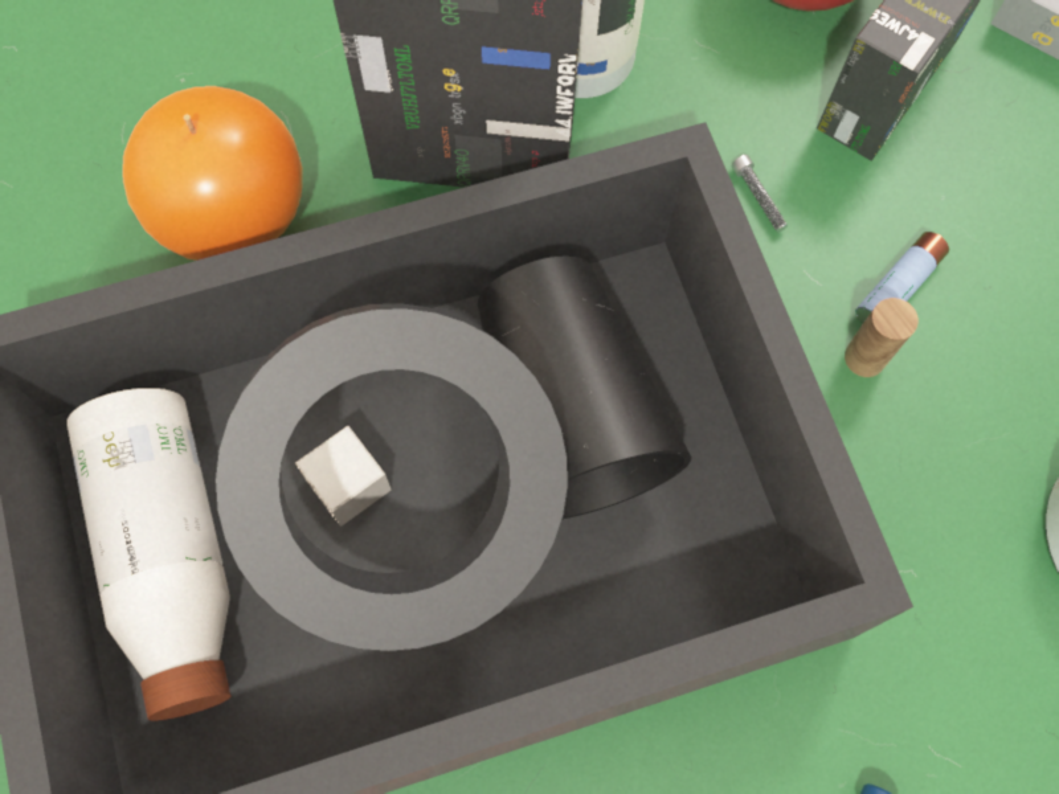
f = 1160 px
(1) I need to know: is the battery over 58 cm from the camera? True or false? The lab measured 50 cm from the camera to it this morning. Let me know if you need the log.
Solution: false
